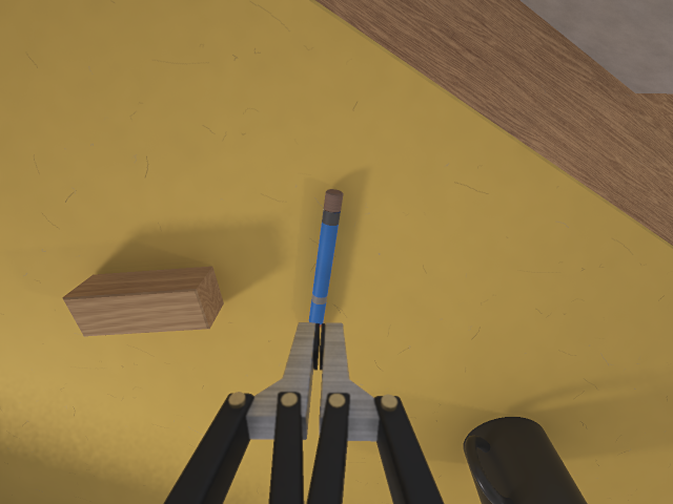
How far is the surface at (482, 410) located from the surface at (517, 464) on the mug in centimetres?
It's about 5.1 cm.
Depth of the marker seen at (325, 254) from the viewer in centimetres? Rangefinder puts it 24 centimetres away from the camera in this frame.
The camera is 24 cm from the marker seen at (325, 254).
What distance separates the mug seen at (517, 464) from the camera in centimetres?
That's 29.5 cm.
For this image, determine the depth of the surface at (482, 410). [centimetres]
33.1 cm.
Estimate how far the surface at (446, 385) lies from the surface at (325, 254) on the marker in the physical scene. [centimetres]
Straight line: 18.8 cm.
